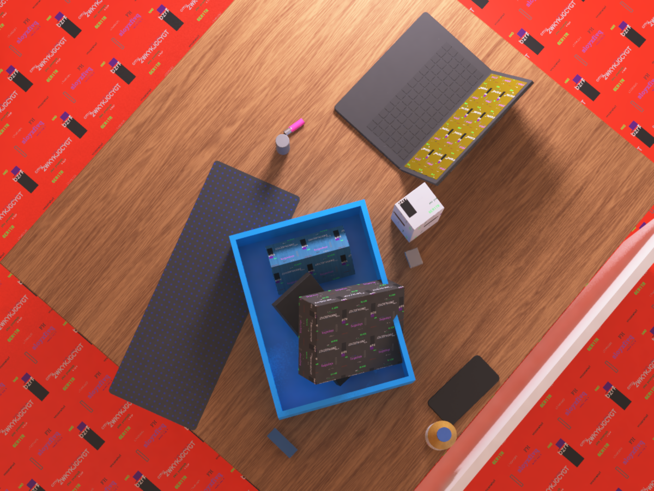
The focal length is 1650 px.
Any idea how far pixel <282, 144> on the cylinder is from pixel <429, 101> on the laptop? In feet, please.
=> 1.1
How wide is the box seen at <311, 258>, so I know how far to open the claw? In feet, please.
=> 0.3
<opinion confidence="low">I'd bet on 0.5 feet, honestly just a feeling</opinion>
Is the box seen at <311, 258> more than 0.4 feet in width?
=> no
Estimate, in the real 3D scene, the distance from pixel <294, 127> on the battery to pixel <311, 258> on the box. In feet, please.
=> 1.1
